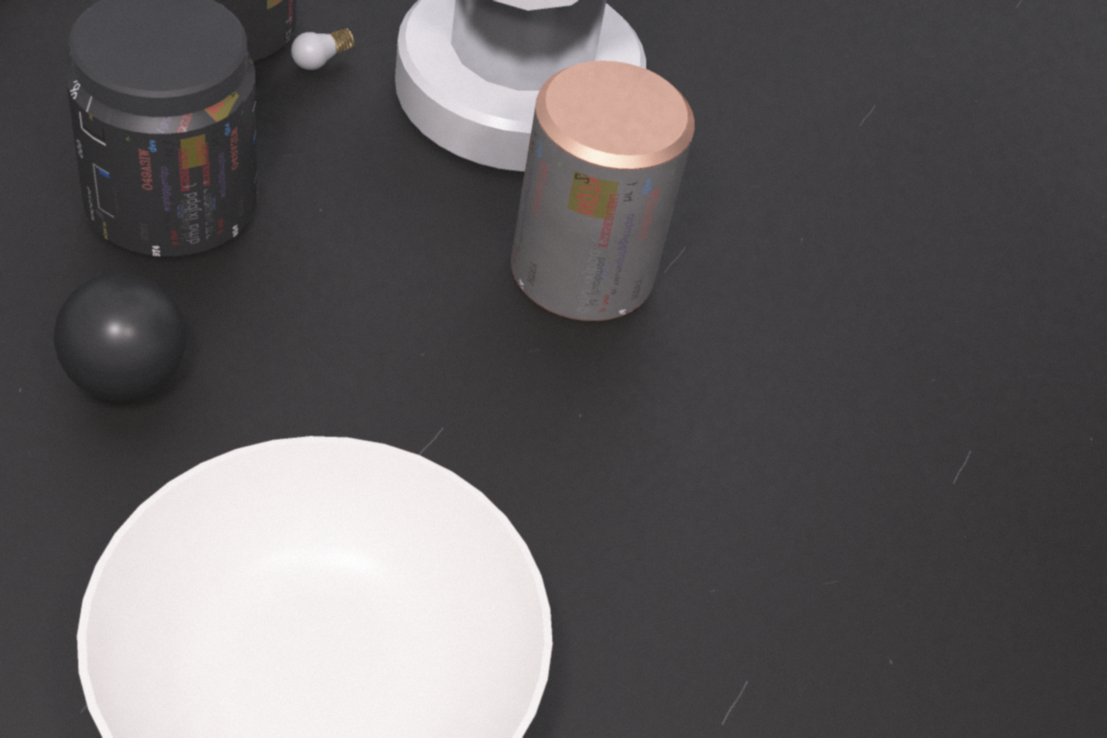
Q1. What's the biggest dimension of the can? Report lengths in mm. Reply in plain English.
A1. The overall length of the can works out to 126 mm.

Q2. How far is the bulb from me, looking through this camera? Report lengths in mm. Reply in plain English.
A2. The distance from the camera to the bulb is 850 mm.

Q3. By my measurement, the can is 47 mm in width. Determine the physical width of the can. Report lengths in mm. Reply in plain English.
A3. For the can, the width is 47 mm.

